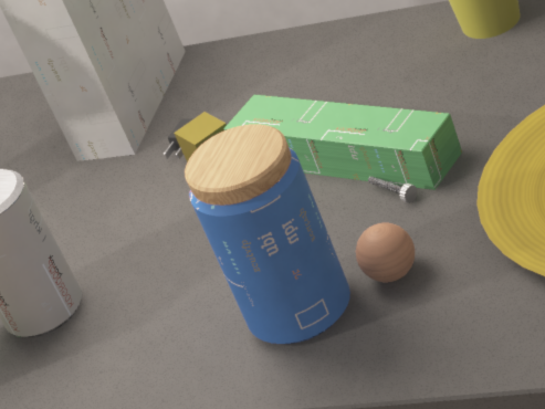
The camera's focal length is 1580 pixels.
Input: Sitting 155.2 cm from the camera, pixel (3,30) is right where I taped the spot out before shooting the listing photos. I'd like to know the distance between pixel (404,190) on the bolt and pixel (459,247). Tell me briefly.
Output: It comes to 6.4 cm.
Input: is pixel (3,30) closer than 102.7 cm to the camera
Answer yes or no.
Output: No.
